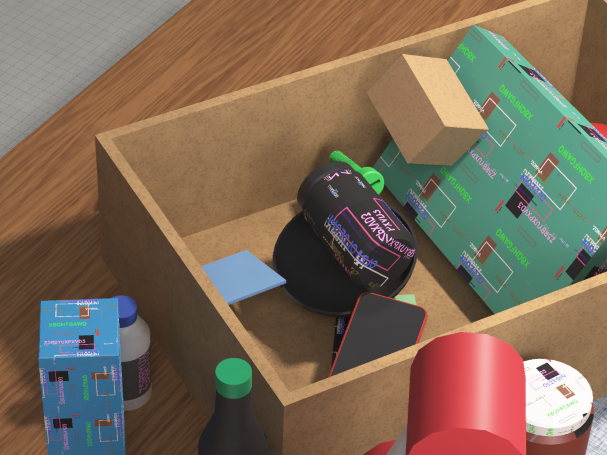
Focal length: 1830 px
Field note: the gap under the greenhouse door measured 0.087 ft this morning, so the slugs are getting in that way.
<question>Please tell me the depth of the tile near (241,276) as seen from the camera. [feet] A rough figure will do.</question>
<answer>The range from the camera to the tile near (241,276) is 6 ft.</answer>
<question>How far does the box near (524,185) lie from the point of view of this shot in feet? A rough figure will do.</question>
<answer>The depth of the box near (524,185) is 6 ft.</answer>
